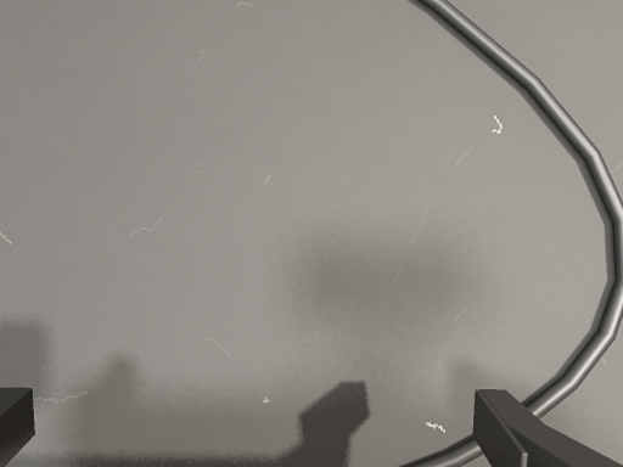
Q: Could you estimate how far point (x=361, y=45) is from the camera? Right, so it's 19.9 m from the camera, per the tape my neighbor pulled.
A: About 19.9 cm, going by the photo. Is 19.9 m a typo?
